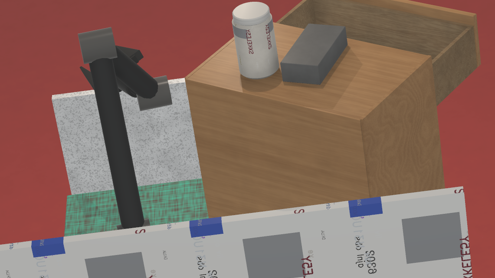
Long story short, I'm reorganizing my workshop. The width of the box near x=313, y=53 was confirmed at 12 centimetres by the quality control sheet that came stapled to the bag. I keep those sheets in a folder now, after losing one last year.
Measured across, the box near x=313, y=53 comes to 12 centimetres.
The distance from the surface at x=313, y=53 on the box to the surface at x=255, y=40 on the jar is 16 centimetres.
